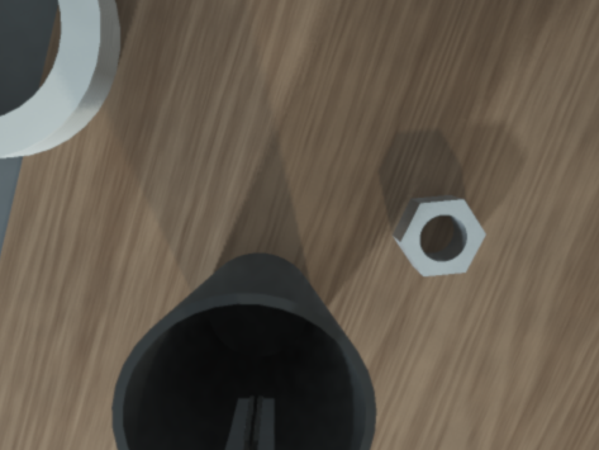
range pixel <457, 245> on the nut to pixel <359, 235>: 0.044m
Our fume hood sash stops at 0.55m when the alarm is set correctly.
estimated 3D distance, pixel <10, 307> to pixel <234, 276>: 0.131m
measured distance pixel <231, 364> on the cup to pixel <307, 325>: 0.038m
